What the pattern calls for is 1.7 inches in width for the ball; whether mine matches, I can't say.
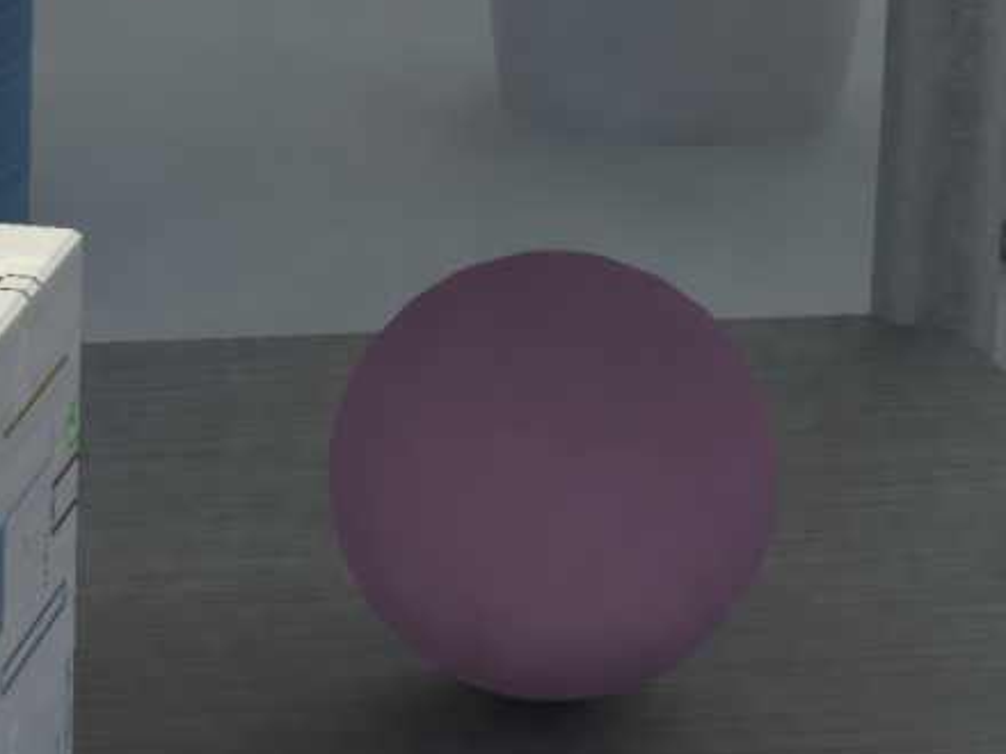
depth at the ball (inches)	29.5
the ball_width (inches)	2.2
